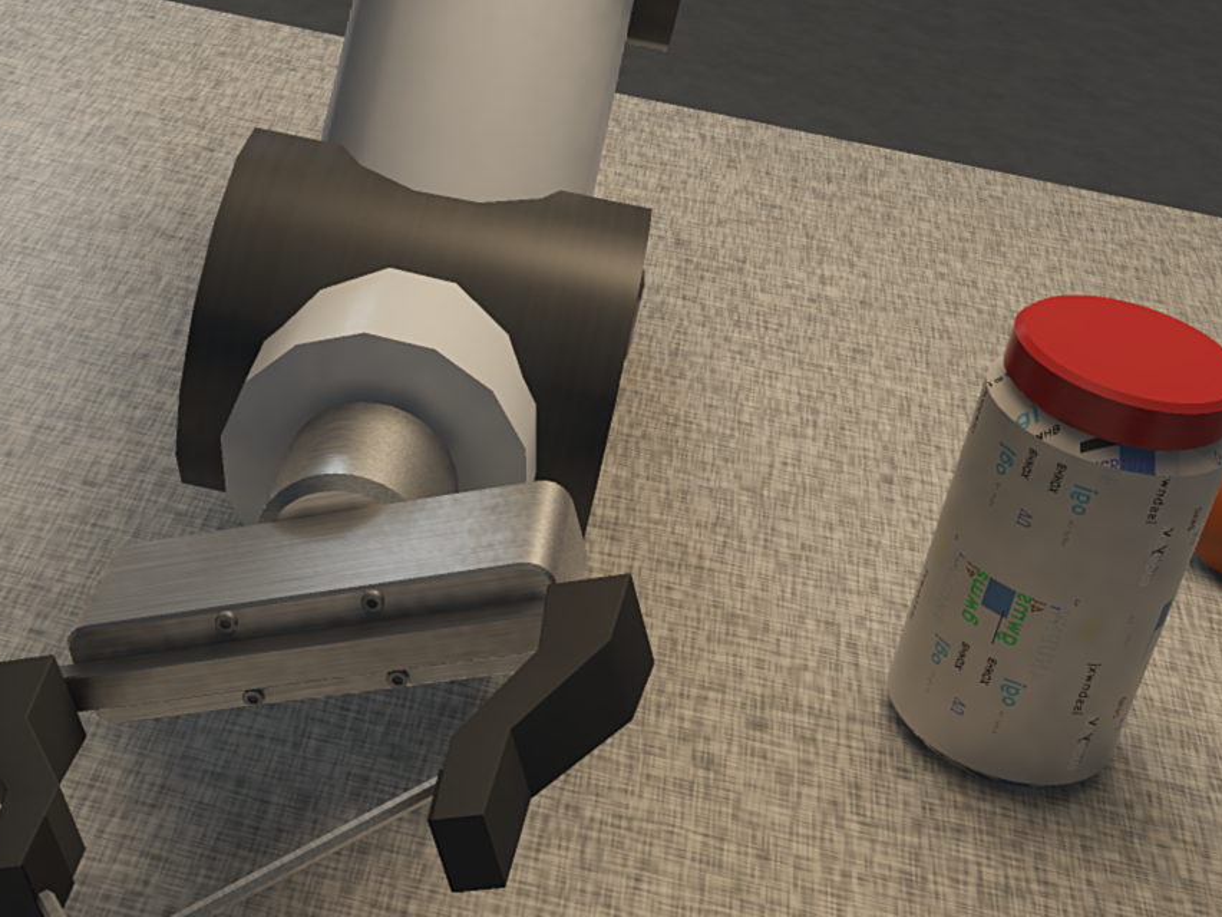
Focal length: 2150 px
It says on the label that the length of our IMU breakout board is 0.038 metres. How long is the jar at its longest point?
Around 0.144 metres.
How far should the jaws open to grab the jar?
Around 0.066 metres.
